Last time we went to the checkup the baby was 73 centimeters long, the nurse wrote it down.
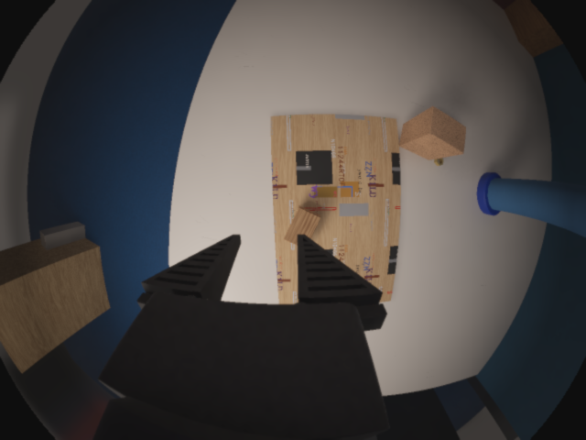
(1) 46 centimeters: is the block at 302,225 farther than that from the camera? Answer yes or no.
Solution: no
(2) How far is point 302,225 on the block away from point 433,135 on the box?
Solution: roughly 21.7 centimeters
